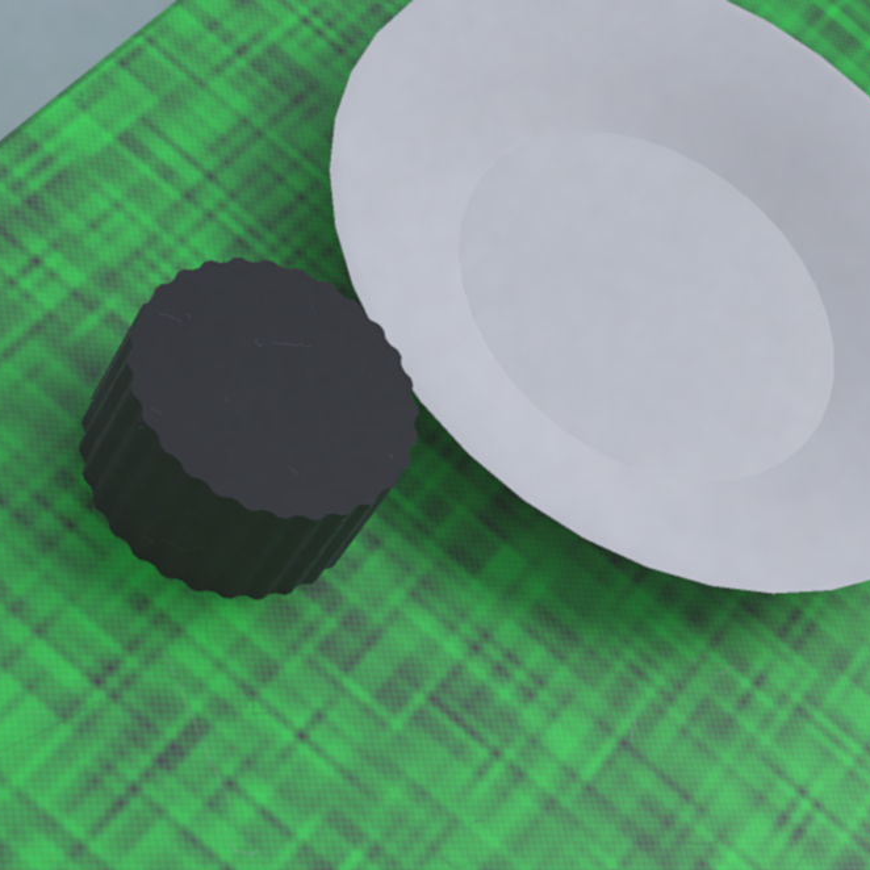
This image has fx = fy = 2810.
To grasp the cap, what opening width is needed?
About 2.2 inches
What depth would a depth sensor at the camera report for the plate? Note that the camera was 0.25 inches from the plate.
0.25 inches can't be right. It looks like about 24.5 inches.
